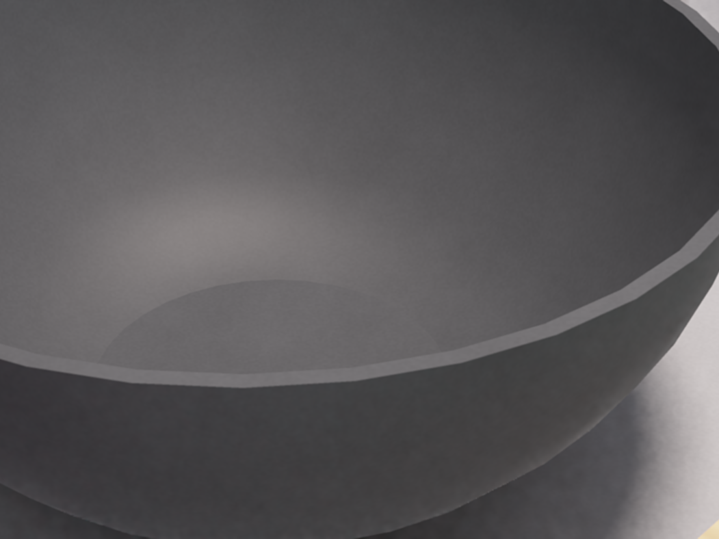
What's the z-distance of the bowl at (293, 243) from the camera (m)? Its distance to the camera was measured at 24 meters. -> I think there's been a mix-up: it looks like 0.376 meters, not 24 meters.
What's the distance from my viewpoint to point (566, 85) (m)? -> roughly 0.359 meters
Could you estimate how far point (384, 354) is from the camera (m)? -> roughly 0.347 meters
